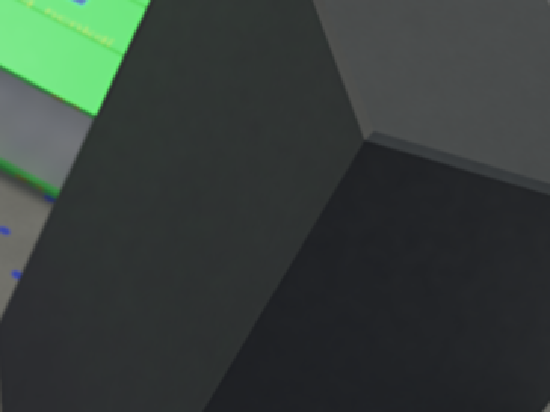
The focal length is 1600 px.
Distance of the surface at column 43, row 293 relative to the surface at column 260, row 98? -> approx. 0.074 m
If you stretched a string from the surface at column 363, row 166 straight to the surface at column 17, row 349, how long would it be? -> approx. 0.106 m
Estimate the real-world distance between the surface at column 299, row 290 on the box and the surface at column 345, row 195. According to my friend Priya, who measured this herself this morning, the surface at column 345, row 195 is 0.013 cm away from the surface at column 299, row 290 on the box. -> Roughly 0.013 m. The 0.013 cm figure must have the wrong number or unit.
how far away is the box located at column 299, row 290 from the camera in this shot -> approx. 0.166 m
